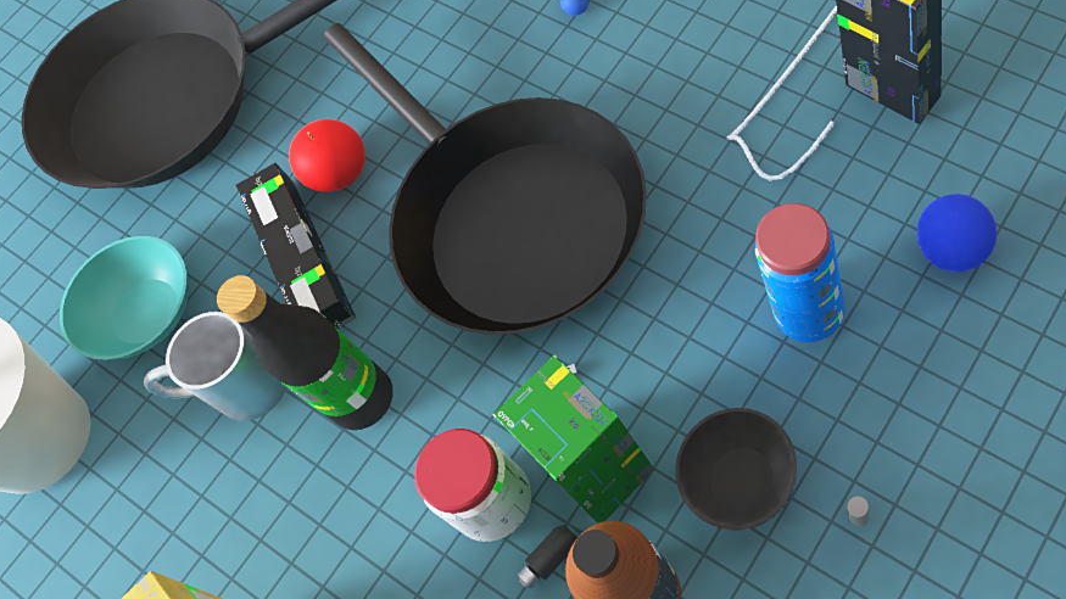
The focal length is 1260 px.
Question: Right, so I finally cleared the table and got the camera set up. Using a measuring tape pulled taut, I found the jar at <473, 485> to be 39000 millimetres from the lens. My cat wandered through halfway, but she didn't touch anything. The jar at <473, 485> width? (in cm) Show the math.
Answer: 39000 millimetres can't be right, so I'll go by the picture.
Depth ≈ 96.6 cm
Edge pixels: (441, 516), (505, 453)
Size in pixels = √((505 − 441)² + (516 − 453)²) = 90 px
Physical size = depth × size in pixels / focal length = 96.6 × 90 / 1260 = 6.9 cm
